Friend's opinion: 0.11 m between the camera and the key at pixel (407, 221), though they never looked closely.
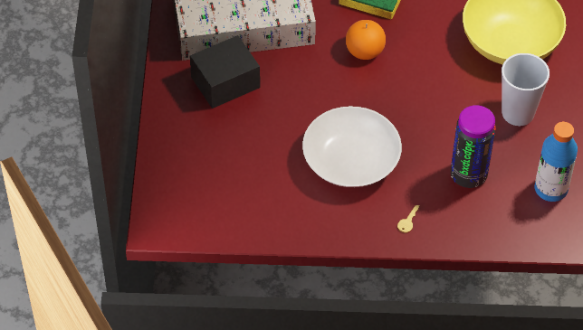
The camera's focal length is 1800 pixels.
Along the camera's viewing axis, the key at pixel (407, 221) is 2.83 m out.
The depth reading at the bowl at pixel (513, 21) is 3.07 m.
